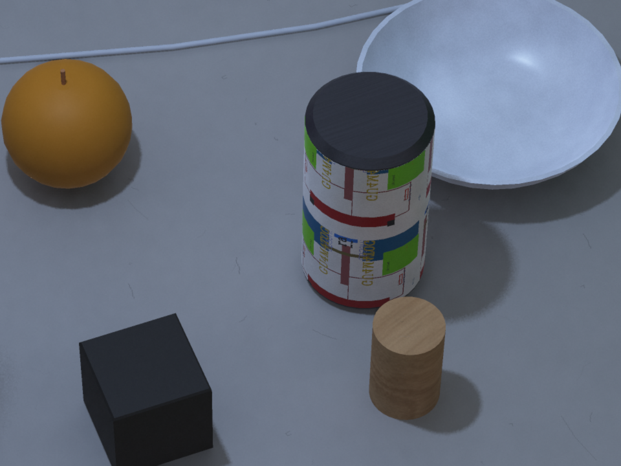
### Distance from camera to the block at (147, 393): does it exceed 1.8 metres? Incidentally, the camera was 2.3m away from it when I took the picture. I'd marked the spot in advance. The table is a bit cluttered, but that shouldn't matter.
yes

